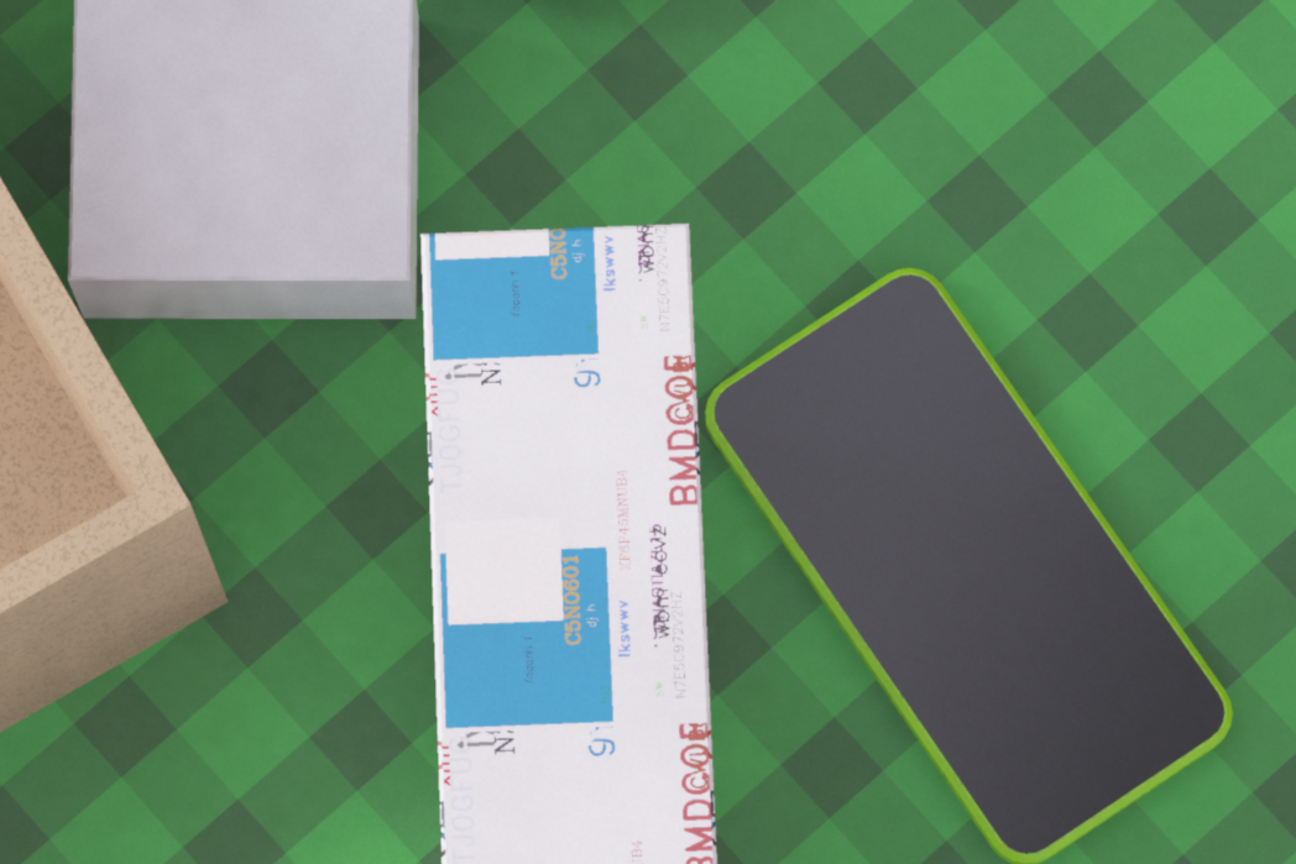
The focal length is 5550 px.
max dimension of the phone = 0.14 meters
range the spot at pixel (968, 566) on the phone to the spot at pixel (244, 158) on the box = 0.2 meters
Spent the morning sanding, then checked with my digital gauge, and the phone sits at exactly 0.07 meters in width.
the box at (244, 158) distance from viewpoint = 1.37 meters
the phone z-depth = 1.39 meters
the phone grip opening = 0.07 meters
